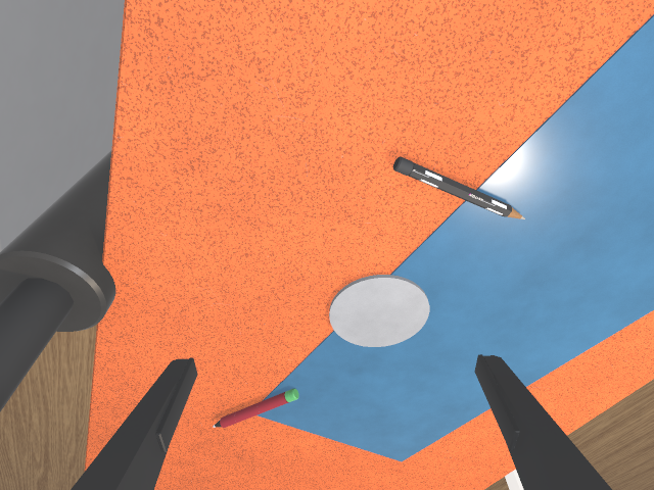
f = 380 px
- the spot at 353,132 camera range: 25.3 centimetres
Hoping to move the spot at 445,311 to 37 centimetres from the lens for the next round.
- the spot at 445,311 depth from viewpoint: 35.6 centimetres
